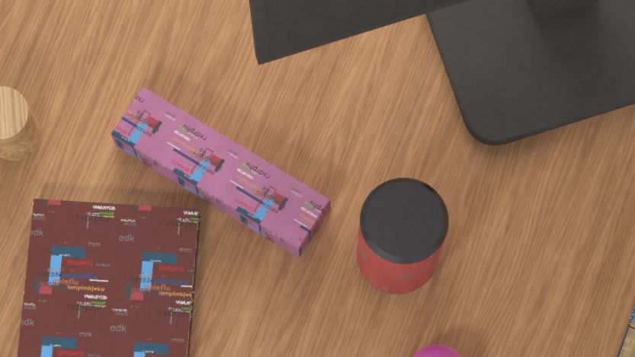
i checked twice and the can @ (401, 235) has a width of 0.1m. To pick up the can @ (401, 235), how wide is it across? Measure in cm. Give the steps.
True size = 10.0 cm (your figure)
No estimate is needed, so the answer is 10.0 cm.
